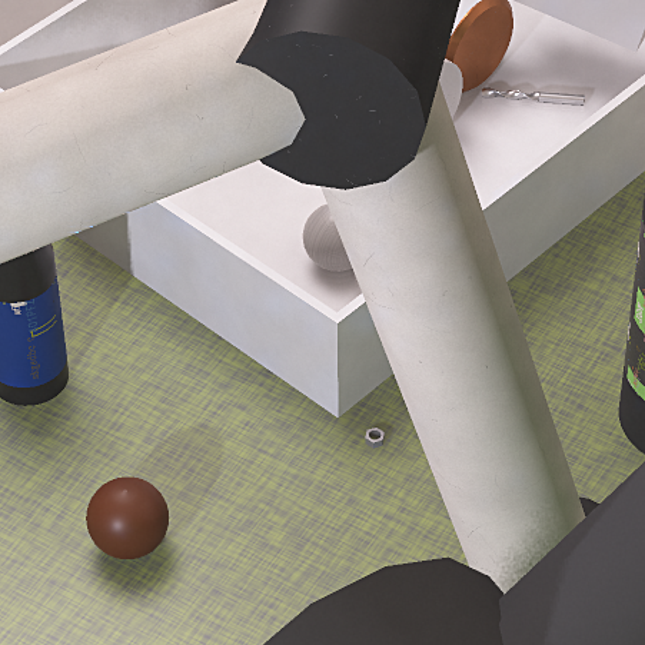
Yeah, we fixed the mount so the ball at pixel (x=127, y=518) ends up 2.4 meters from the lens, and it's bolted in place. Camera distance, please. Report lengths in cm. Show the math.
Distance = 240.0 cm (from the question)
No estimate is needed, so the answer is 240.0 cm.
